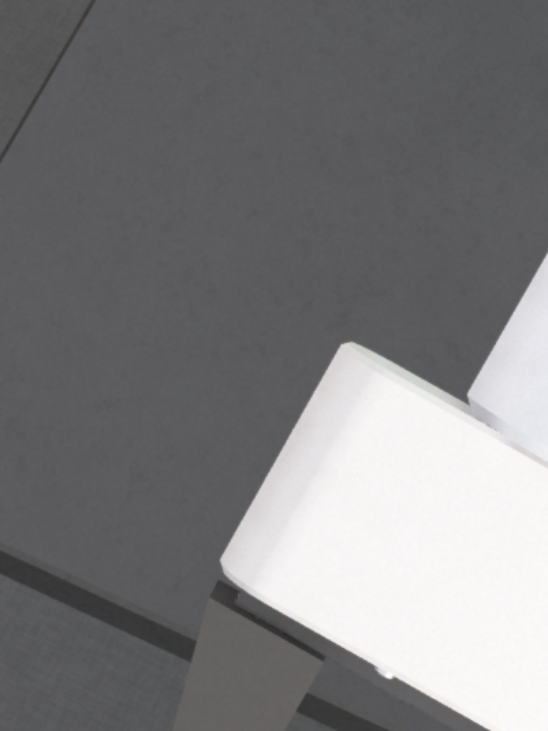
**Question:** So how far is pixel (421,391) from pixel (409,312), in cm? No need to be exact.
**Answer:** 26

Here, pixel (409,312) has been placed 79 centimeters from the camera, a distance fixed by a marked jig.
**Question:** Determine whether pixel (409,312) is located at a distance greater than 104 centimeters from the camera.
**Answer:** no

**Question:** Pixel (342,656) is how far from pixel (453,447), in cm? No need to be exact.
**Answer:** 6

